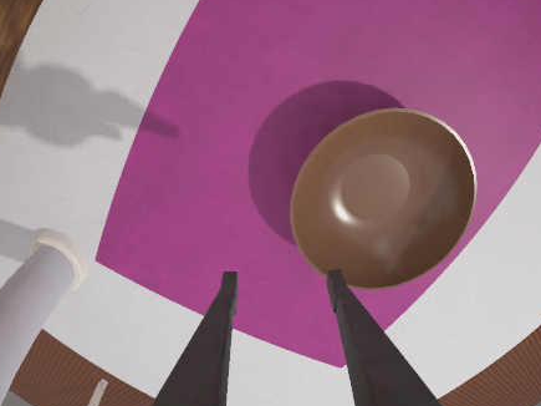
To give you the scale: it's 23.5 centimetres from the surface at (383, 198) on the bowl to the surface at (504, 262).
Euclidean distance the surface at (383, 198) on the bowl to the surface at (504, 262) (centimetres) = 23.5
